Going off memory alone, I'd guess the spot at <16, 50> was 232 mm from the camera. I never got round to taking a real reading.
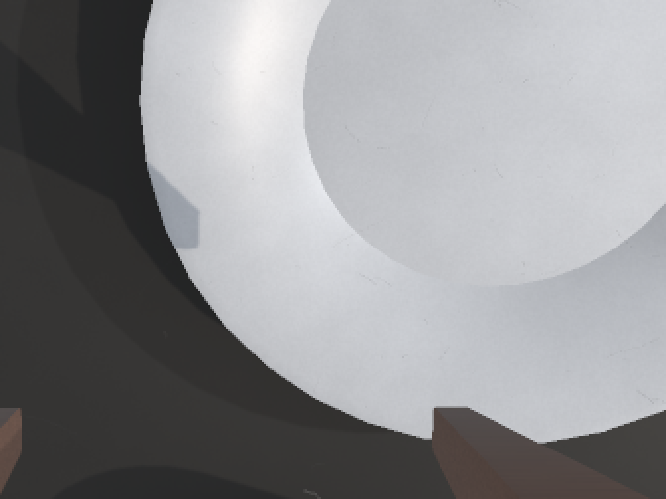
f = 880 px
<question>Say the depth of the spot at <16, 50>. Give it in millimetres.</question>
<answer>196</answer>
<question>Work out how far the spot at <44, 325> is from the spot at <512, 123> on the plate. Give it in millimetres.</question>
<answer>124</answer>
